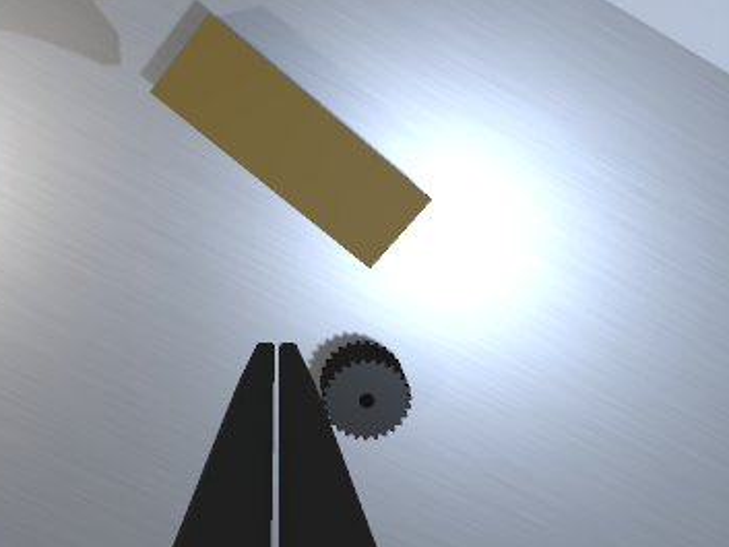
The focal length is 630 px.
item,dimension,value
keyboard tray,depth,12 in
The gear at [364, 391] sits 12.6 in from the camera.
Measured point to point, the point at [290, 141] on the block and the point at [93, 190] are 4.1 in apart.
